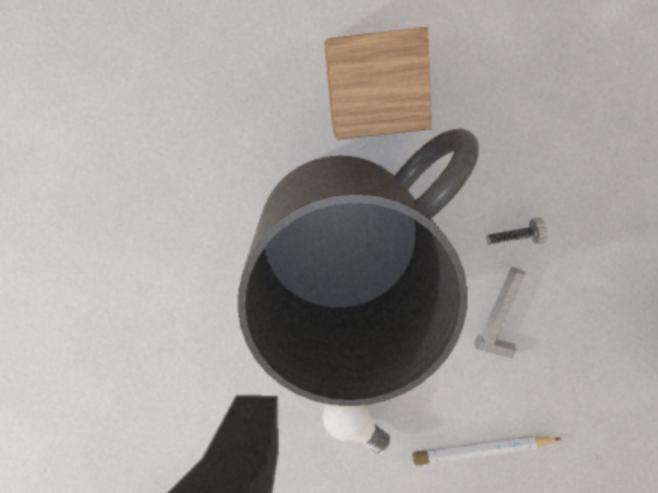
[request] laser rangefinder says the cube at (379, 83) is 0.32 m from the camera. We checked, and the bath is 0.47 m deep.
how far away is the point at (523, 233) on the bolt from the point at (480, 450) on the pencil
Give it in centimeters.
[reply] 19.6
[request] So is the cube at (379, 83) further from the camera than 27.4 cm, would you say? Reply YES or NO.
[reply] YES
